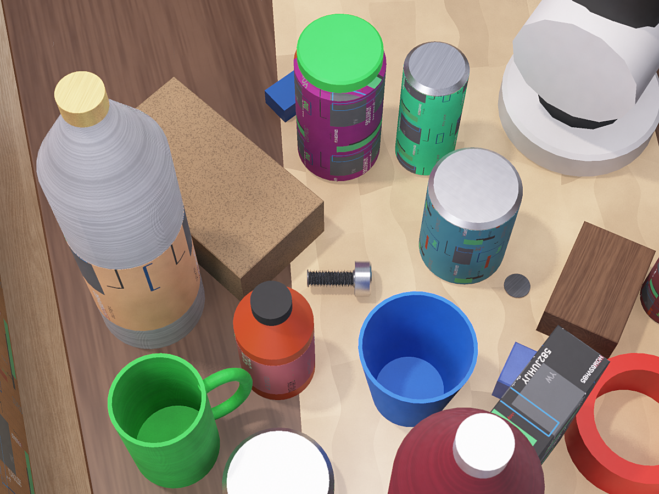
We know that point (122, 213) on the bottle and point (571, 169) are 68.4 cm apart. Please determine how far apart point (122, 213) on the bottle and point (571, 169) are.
68.4 cm
